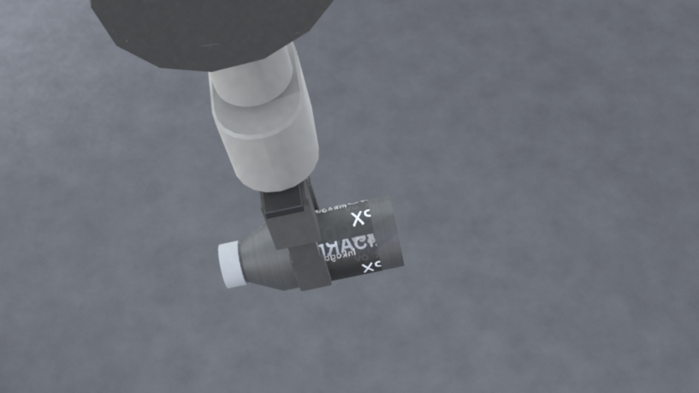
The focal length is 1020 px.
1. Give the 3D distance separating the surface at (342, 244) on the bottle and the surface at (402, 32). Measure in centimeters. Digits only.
161
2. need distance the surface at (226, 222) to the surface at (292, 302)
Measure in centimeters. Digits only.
21.5
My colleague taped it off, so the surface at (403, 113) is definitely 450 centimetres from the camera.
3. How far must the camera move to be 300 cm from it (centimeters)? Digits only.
150
